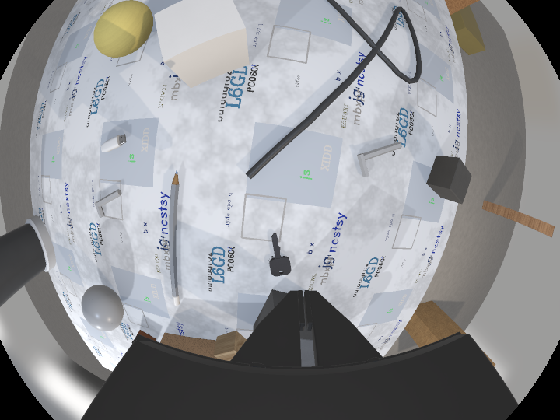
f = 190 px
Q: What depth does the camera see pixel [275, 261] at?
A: I'd estimate 162mm.
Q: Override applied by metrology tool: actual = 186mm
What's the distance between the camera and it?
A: It's 186mm away.
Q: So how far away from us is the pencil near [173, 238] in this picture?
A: It's 166mm away.
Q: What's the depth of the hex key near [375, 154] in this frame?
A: 165mm from the camera.
